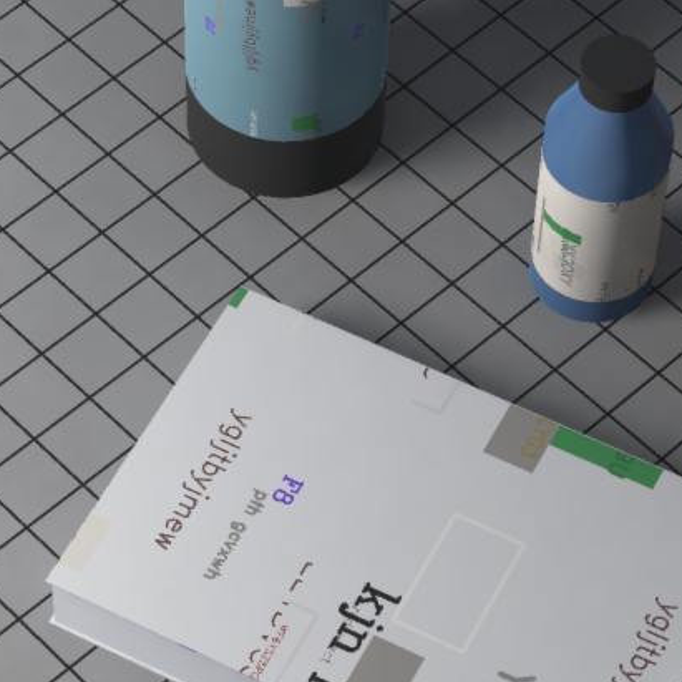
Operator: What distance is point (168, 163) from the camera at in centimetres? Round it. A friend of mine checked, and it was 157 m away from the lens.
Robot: Roughly 157cm. The 157 m figure must have the wrong number or unit.
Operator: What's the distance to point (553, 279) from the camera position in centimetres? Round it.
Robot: ~152cm.
